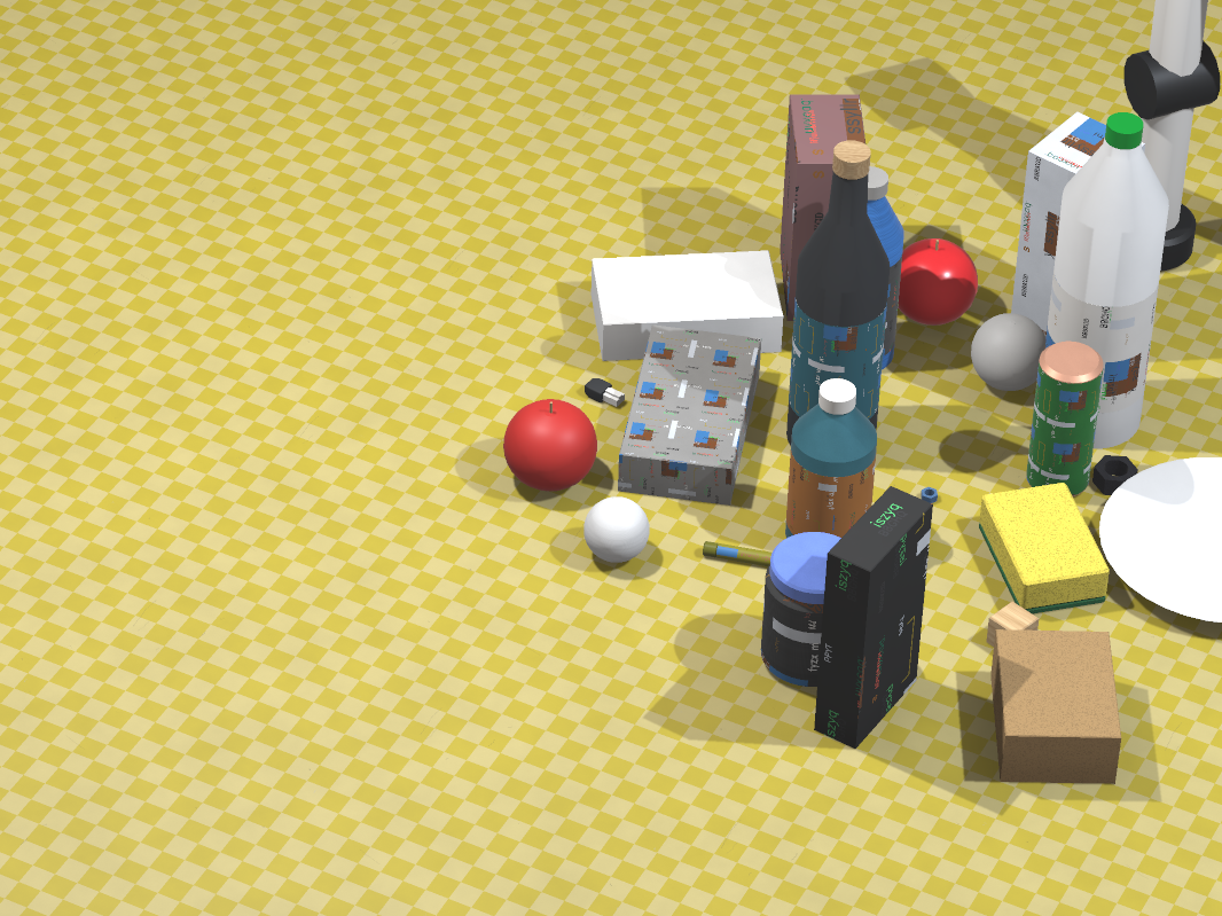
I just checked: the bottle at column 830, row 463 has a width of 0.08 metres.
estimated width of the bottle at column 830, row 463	0.08 metres.
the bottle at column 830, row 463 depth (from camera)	4.18 metres.
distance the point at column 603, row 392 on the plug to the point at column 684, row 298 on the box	0.14 metres.
